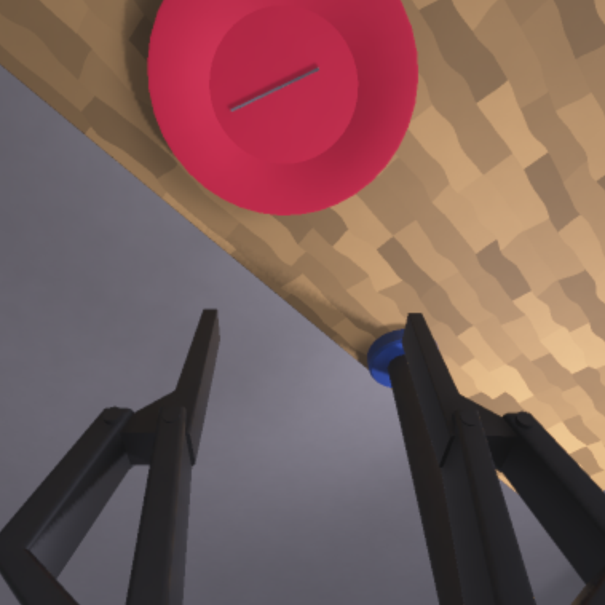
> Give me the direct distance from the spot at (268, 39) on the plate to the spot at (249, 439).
Close to 158.7 cm.
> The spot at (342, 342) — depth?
Estimated at 54.3 cm.
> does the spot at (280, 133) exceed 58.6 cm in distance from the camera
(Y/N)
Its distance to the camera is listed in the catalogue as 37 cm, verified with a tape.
N
